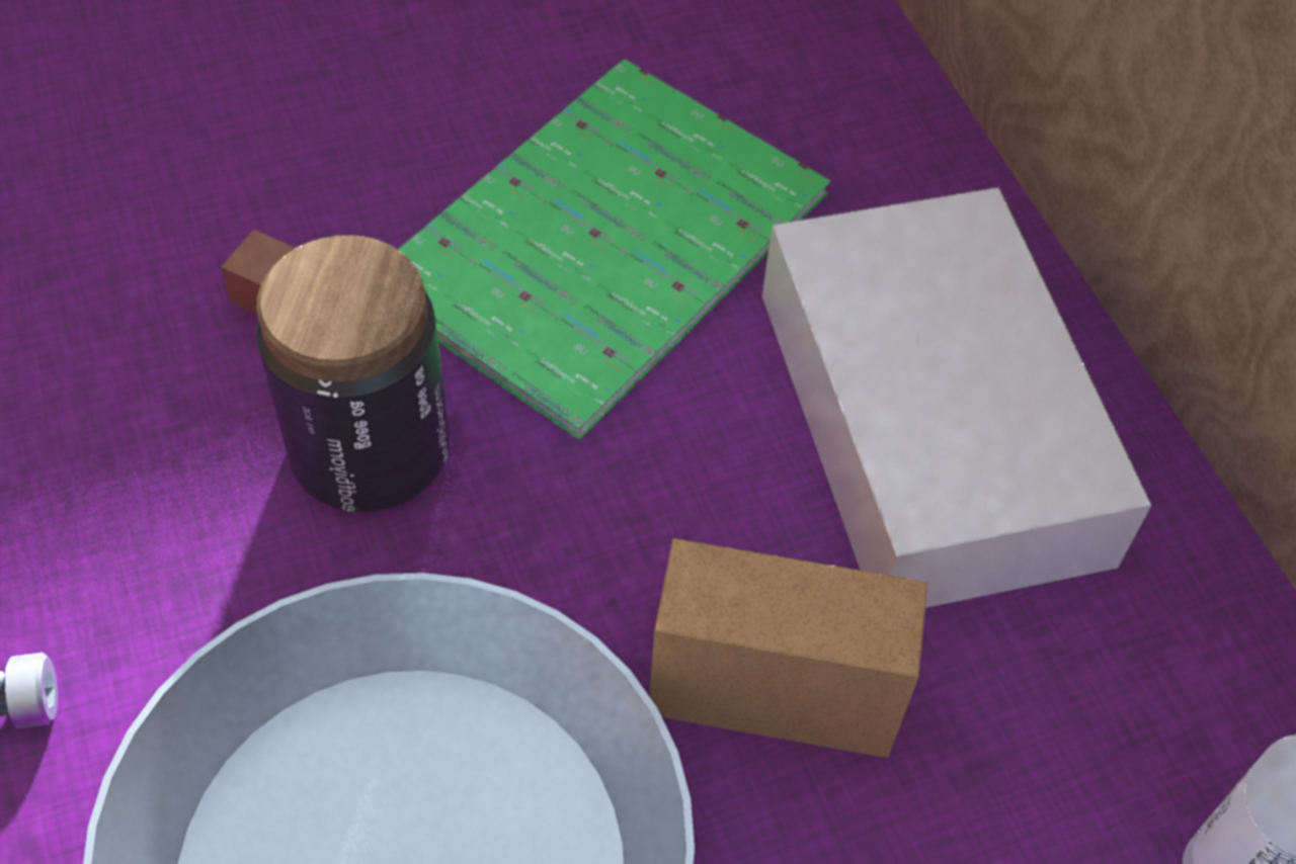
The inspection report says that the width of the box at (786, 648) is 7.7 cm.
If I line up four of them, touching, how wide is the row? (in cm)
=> 30.8 cm
